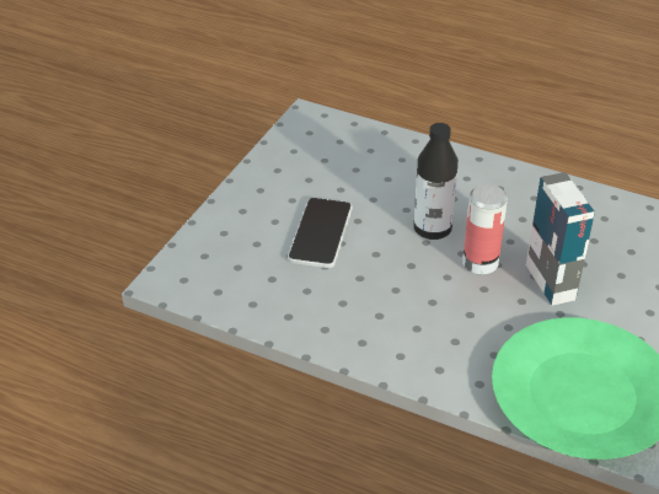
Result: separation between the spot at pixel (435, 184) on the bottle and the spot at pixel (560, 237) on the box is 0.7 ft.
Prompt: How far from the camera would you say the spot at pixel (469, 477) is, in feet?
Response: 6.8 ft

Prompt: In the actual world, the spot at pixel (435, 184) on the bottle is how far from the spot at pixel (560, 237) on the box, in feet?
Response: 0.7 ft

